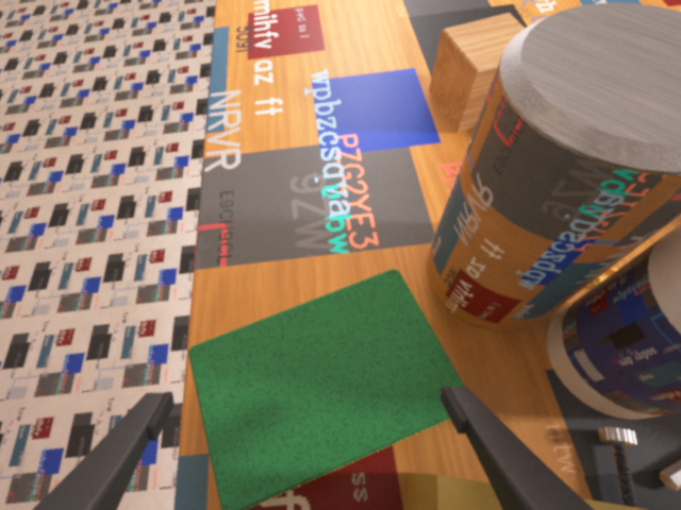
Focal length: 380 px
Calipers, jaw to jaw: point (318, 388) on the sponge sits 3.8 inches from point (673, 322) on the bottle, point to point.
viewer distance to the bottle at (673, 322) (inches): 3.9
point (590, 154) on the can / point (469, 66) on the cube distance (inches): 5.1
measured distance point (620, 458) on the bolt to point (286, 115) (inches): 8.5
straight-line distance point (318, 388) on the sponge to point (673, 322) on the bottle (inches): 3.8
